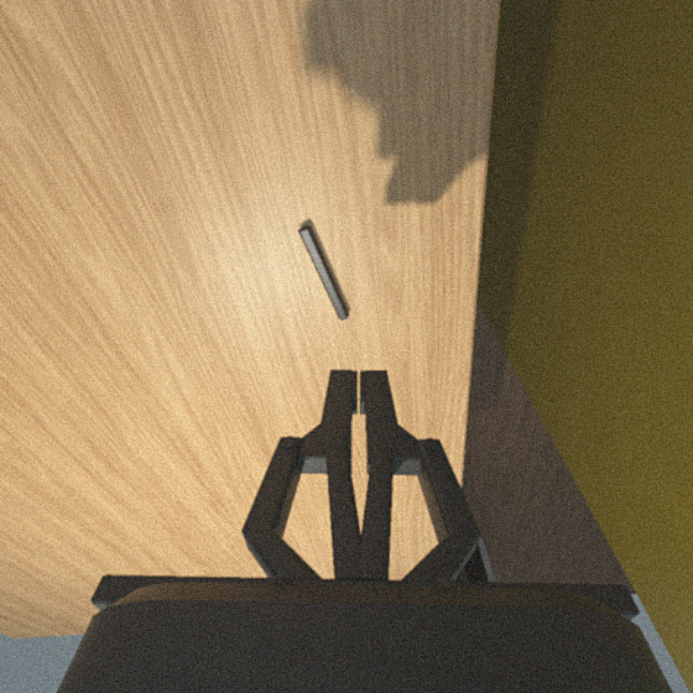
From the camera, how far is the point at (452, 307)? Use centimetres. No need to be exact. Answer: 23 cm
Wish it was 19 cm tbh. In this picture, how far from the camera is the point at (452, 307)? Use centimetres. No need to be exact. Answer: 23 cm
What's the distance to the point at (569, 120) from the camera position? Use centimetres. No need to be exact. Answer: 62 cm
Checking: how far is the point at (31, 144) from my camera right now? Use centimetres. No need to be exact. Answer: 17 cm
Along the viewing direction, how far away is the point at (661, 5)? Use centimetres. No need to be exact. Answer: 42 cm
